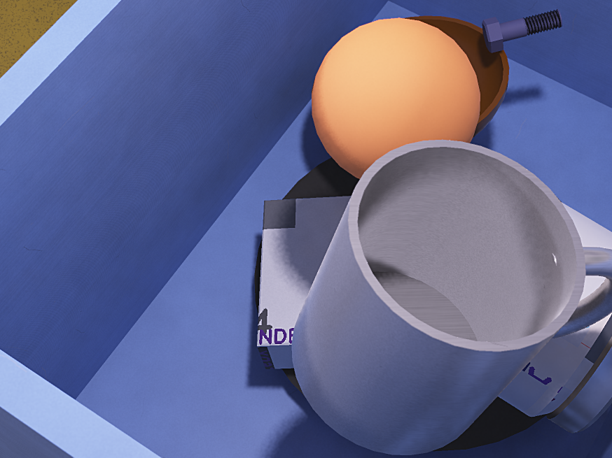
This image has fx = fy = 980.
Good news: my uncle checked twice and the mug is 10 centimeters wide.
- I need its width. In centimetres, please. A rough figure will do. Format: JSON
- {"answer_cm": 10}
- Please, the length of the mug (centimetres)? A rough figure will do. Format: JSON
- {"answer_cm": 14}
